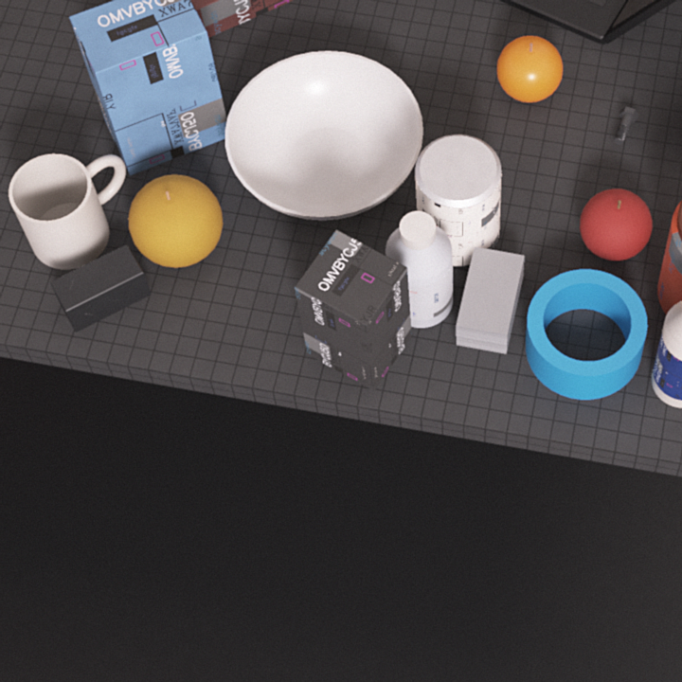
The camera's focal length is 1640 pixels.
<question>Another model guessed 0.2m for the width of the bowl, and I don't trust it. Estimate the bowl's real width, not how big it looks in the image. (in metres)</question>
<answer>~0.18m</answer>
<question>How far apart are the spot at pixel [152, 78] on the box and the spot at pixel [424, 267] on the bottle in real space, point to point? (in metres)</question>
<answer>~0.3m</answer>
